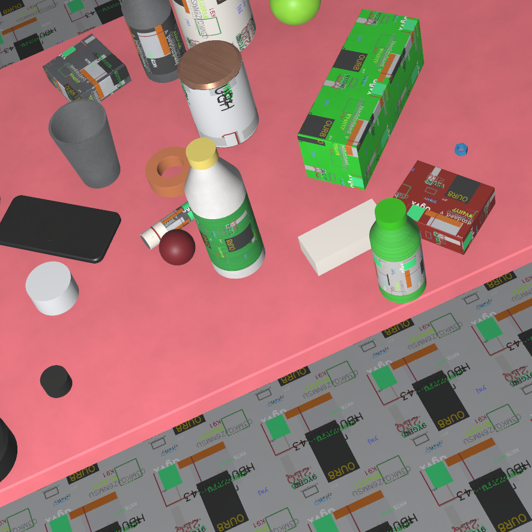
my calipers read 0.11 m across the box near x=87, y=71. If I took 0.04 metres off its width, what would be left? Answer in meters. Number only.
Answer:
0.07
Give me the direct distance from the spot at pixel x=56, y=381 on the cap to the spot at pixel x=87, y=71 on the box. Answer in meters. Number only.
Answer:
0.57
